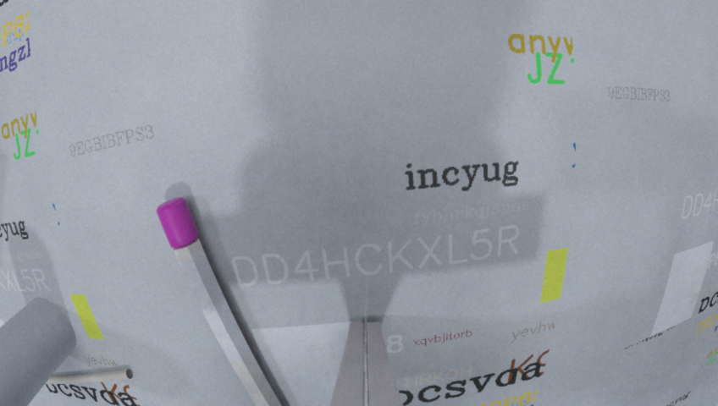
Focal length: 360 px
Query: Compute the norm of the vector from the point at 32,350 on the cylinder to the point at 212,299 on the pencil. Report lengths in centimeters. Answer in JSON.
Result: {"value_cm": 8.4}
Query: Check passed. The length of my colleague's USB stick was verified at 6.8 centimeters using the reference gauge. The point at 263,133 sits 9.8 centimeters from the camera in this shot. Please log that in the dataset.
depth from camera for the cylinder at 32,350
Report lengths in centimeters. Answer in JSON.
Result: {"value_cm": 8.9}
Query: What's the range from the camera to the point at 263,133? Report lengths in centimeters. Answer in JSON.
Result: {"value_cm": 9.8}
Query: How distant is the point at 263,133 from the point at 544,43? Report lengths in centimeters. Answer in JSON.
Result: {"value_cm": 8.9}
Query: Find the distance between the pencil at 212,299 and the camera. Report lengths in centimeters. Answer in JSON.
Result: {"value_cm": 10.3}
